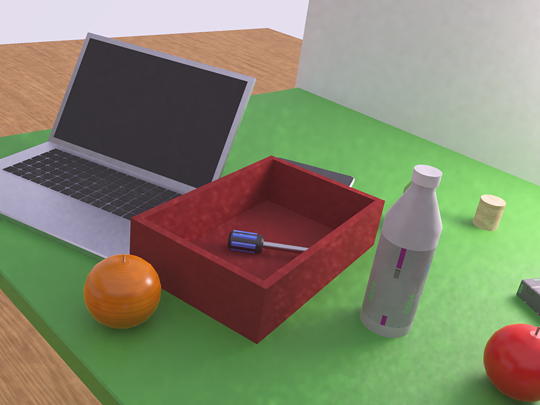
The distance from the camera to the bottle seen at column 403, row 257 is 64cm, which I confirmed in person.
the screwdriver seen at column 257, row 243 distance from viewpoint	79cm
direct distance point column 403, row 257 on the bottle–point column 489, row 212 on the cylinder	37.9cm
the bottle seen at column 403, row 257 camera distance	64cm
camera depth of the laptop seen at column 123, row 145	96.6cm
